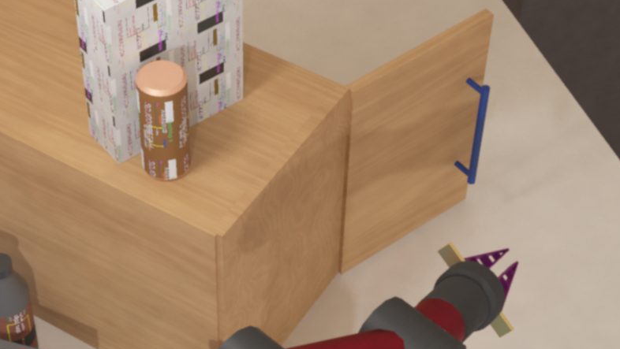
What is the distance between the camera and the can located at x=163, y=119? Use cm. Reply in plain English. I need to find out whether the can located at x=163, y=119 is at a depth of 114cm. The camera sees the can located at x=163, y=119 at a depth of 159cm.
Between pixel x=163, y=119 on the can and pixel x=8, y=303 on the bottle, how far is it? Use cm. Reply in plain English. A string stretched from pixel x=8, y=303 on the bottle to pixel x=163, y=119 on the can would measure 36cm.
